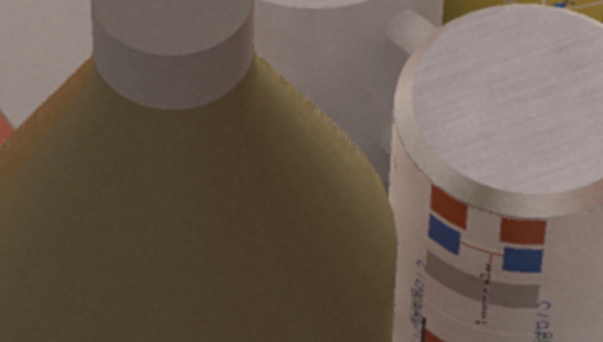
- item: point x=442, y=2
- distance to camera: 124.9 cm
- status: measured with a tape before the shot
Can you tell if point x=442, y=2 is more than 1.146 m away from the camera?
yes
